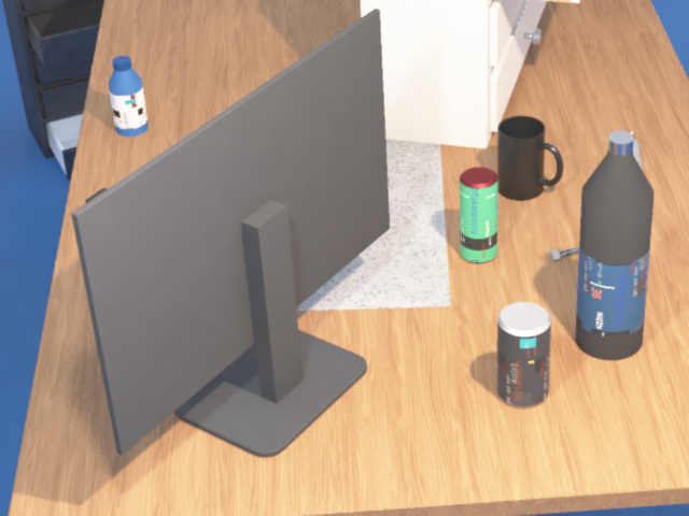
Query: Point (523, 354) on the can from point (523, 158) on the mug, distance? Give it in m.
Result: 0.47 m
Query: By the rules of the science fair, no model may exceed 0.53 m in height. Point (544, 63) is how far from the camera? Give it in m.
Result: 2.62 m
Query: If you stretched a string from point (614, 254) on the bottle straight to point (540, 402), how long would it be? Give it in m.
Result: 0.21 m
